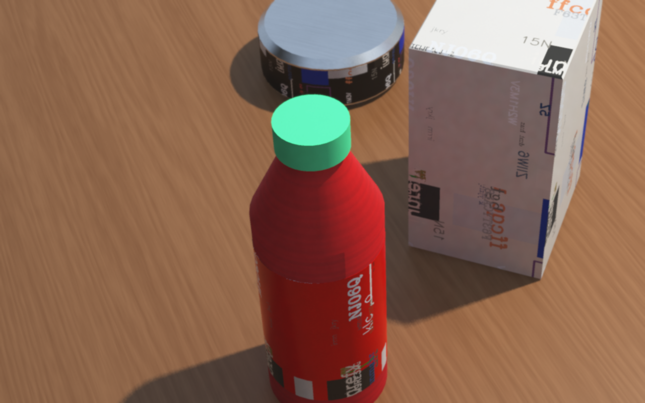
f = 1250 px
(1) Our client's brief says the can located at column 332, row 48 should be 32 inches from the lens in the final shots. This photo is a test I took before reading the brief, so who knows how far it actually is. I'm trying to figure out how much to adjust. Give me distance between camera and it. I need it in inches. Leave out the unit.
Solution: 28
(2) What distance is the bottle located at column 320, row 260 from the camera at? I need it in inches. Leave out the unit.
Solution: 19
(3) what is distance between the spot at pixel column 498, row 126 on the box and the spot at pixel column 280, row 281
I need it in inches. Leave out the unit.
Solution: 5
